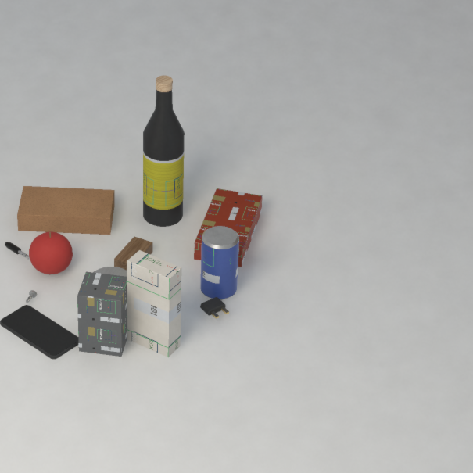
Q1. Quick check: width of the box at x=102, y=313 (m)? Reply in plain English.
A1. Somewhere near 0.08 meters.

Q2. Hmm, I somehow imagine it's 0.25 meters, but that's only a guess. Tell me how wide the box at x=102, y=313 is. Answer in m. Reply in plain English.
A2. About 0.08 meters across.

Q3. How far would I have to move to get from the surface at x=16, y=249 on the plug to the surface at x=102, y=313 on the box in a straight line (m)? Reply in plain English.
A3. They're about 0.34 meters apart.

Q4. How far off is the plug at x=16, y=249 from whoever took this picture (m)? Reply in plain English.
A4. Somewhere near 3.15 meters.

